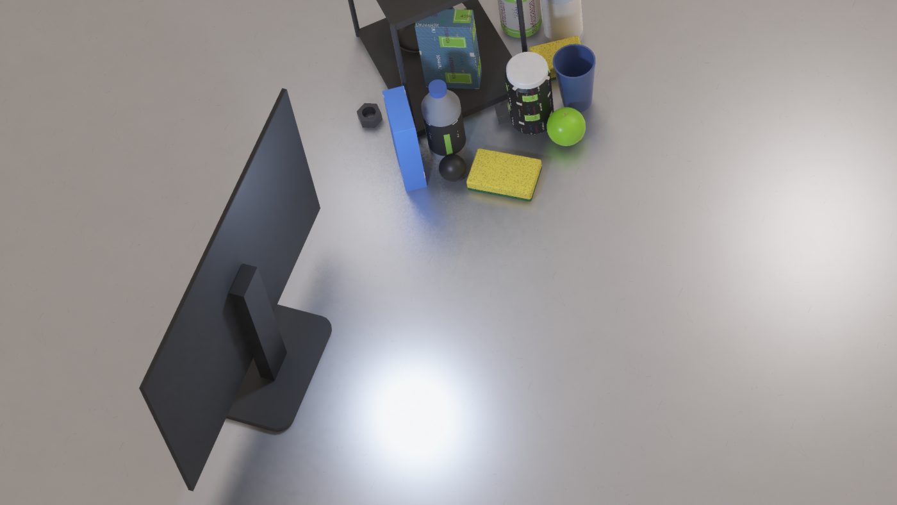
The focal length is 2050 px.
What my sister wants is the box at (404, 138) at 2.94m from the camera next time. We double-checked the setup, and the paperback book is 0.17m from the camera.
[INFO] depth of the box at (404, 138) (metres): 3.4
